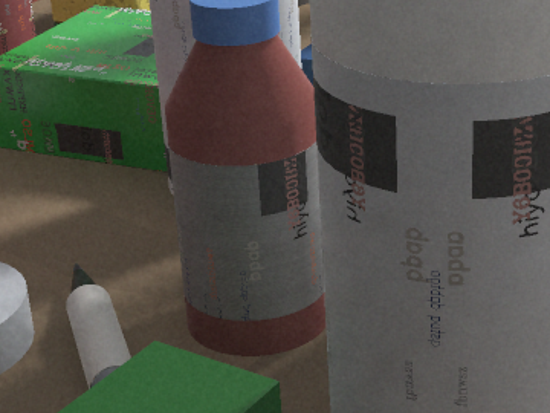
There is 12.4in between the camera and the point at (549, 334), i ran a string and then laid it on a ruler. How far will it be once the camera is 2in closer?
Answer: 10.4in.
